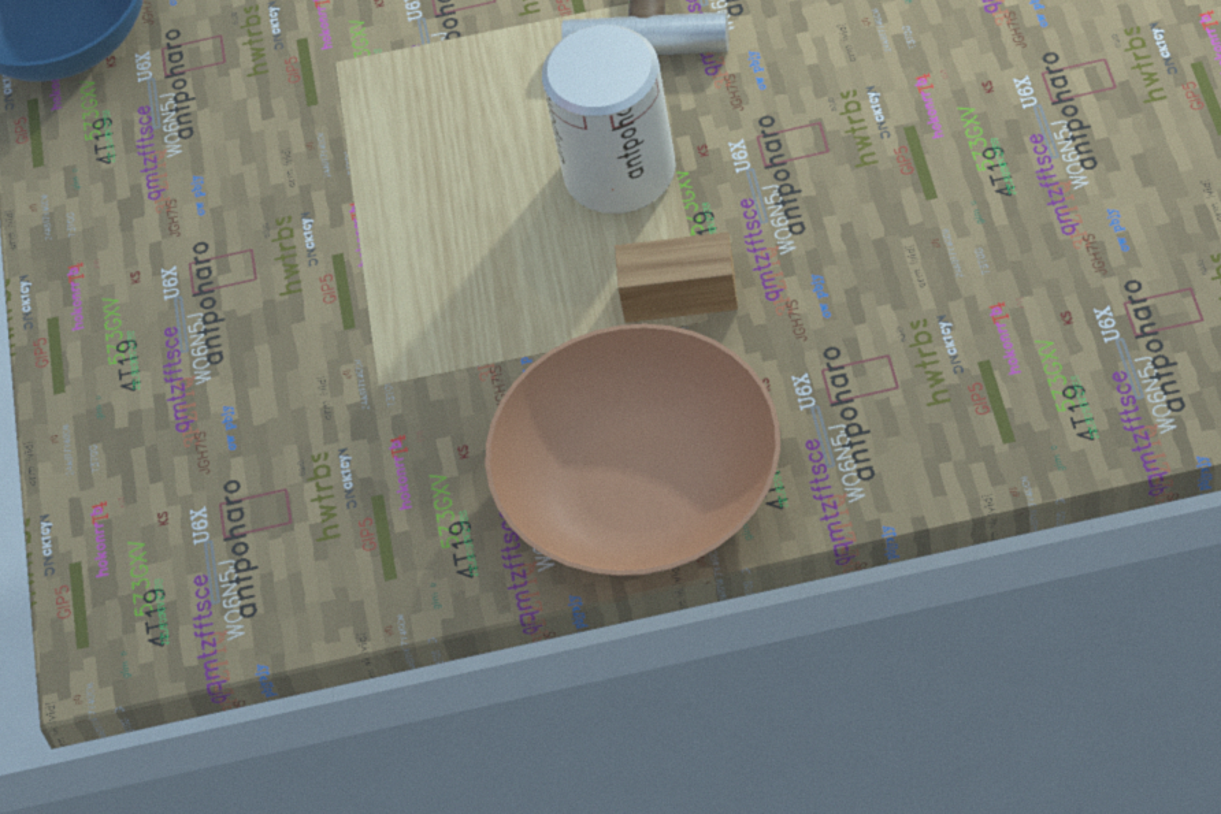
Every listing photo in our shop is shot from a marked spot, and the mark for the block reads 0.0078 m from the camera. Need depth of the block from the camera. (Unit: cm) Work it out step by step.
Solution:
0.0078 m can't be right, so I'll go by the picture.
True span ≈ 7.2 cm
Edges: (617, 284), (732, 270)
Span in the image = √((732 - 617)² + (284 - 270)²) = 116 px
Focal length ≈ 3140 px
Distance from the camera = focal length · true span / span in the image = 3140 · 7.2 / 116 = 194.9 cm
